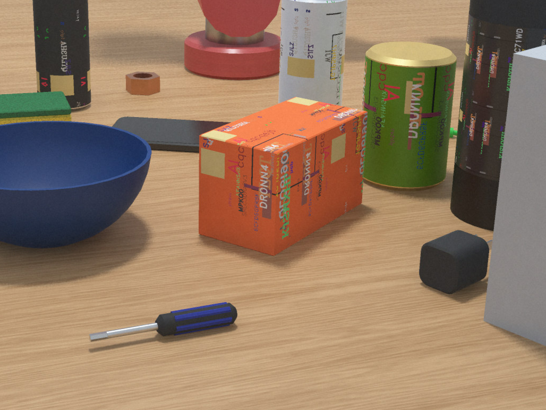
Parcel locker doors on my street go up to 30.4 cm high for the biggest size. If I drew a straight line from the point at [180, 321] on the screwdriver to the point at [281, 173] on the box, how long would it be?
That's roughly 14.8 cm.
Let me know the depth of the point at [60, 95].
98.3 cm or so.
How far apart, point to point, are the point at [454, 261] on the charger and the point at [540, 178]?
It's about 9.8 cm.
